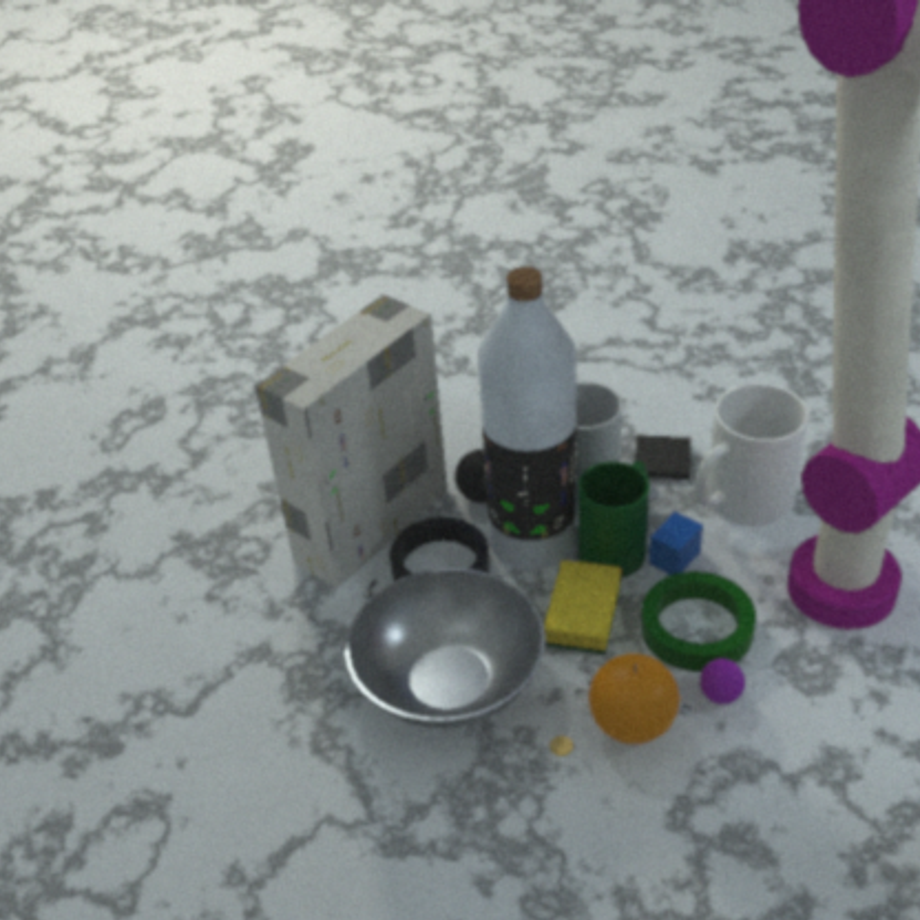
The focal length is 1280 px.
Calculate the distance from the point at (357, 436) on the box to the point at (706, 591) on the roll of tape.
36.1 centimetres
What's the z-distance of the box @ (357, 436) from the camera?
117.6 centimetres
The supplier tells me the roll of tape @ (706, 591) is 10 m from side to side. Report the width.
10 m can't be right. It looks like about 10.3 centimetres.
